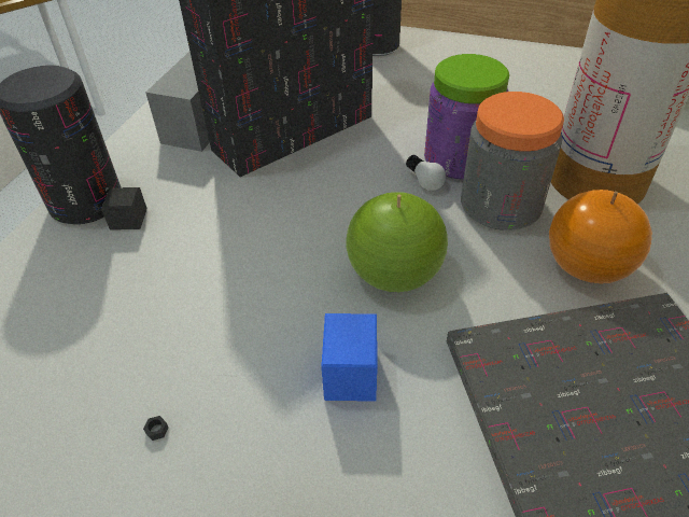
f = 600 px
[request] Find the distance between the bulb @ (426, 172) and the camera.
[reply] Approximately 54 centimetres.
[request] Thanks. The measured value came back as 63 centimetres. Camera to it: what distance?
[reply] Using the given value, 63 centimetres.
